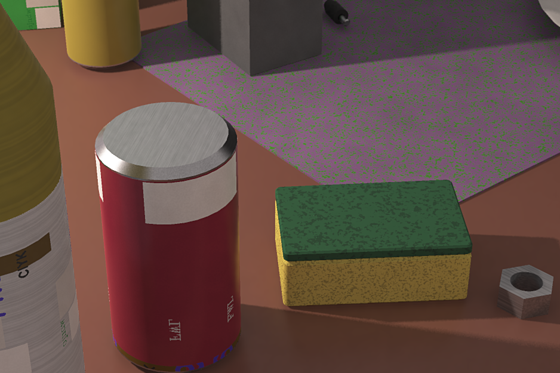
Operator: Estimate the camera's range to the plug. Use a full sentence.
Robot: Along the camera's viewing axis, the plug is 93.2 cm out.
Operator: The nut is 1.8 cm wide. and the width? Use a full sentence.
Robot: The width across the nut works out to 1.8 cm.
